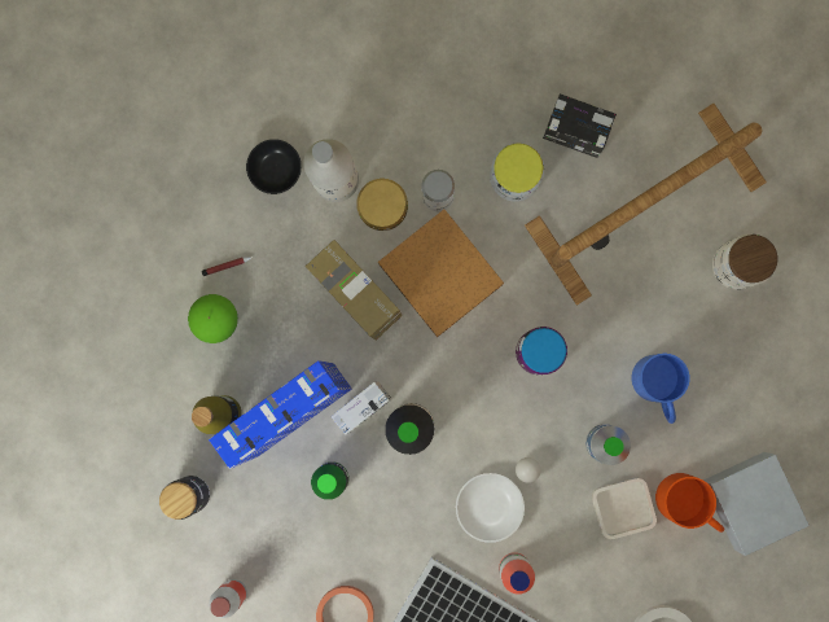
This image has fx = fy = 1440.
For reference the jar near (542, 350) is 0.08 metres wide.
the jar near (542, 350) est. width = 0.08 metres
